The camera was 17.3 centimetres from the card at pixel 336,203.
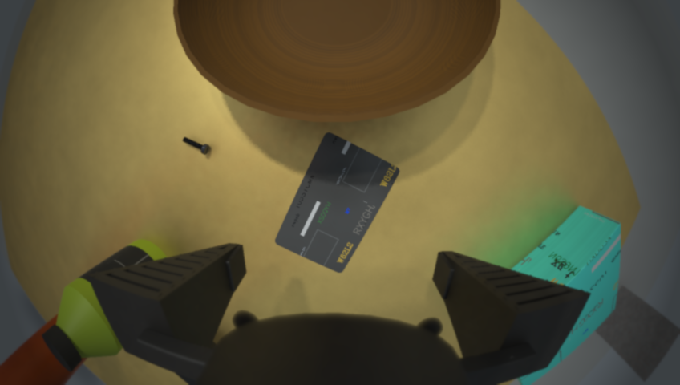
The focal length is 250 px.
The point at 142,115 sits 15.9 centimetres from the camera.
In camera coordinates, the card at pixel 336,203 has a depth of 17.3 centimetres.
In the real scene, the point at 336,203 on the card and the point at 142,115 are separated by 17.6 centimetres, point to point.
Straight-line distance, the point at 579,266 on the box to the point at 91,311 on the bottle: 35 centimetres.
